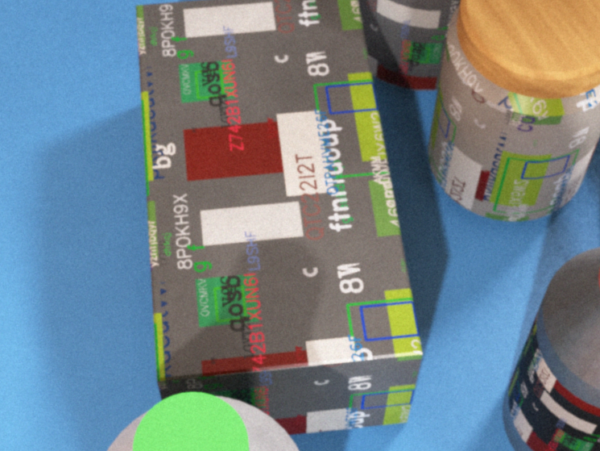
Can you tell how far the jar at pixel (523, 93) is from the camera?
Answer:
about 43 centimetres
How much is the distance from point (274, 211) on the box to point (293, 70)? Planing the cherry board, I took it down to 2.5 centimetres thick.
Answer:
about 6 centimetres
